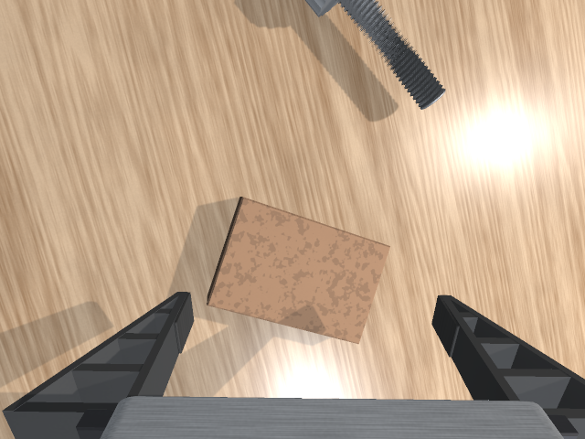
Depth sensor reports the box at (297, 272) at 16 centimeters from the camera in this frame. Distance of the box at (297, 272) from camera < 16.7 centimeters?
yes
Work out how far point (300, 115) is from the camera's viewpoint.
17.4 centimeters
